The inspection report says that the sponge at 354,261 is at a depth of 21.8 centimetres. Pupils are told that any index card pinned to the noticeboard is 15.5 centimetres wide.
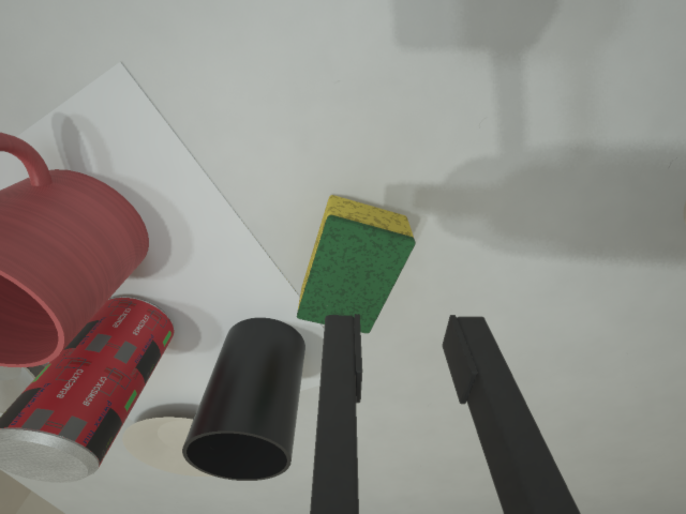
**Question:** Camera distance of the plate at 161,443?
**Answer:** 42.6 centimetres

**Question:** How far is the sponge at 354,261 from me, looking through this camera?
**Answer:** 21.8 centimetres

